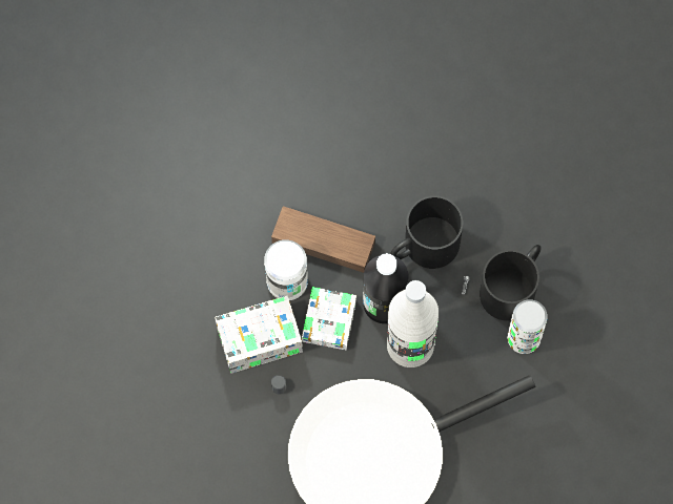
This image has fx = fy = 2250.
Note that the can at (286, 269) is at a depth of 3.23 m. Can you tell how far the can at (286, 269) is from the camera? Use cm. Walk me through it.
Distance from the camera: about 323.0 cm (from the question)
Answer: 323.0 cm
